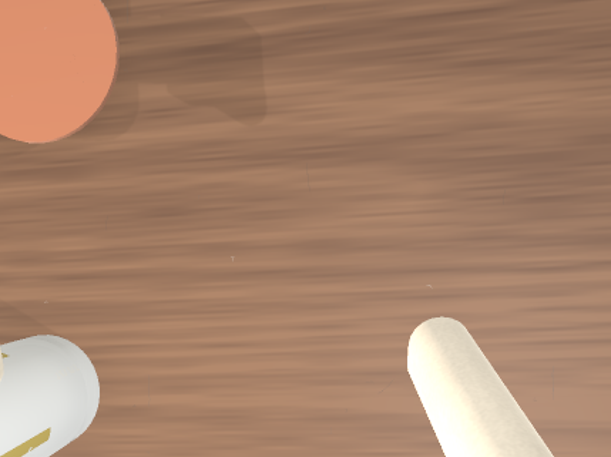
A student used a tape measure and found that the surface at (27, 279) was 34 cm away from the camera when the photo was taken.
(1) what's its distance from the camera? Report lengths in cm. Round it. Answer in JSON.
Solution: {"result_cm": 34}
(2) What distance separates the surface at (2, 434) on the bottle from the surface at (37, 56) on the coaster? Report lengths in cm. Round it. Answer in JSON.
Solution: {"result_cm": 20}
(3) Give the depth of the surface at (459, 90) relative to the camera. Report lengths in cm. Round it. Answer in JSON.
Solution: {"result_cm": 32}
